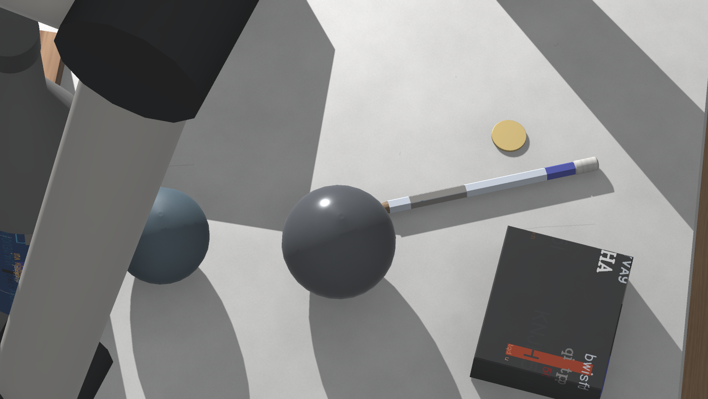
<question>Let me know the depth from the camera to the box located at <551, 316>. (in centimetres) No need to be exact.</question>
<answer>162cm</answer>
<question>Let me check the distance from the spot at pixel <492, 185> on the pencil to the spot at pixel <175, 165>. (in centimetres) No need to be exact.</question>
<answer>19cm</answer>
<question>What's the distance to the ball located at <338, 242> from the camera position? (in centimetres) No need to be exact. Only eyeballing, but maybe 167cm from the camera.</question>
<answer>160cm</answer>
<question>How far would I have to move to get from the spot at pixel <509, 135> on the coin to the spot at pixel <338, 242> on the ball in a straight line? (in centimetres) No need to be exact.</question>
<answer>16cm</answer>
